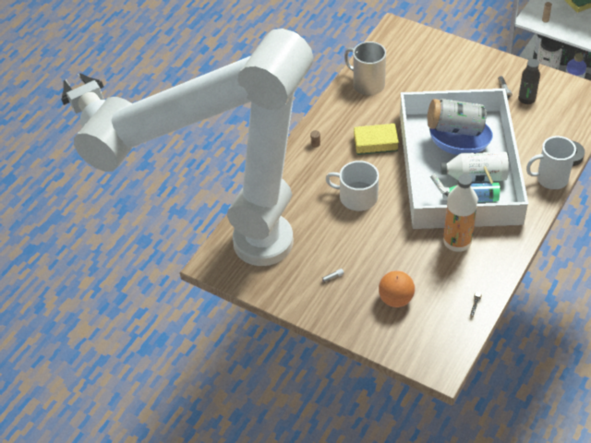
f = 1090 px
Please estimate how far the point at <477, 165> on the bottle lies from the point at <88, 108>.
roughly 0.93 meters
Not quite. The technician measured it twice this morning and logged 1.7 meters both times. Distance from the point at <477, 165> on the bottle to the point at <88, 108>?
1.7 meters
